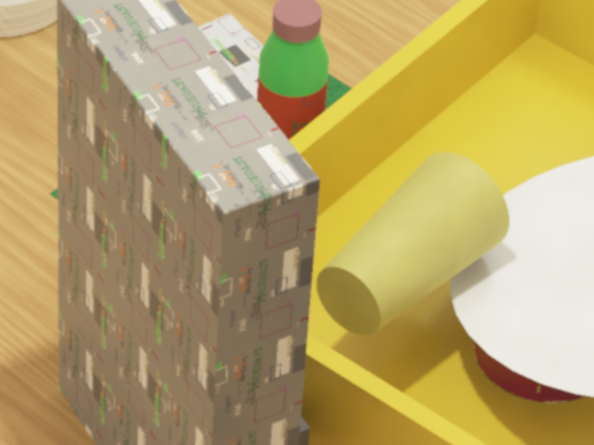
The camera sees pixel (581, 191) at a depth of 1.83 m.
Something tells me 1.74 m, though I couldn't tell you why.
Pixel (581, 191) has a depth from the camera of 1.83 m.
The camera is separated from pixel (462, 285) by 1.77 m.
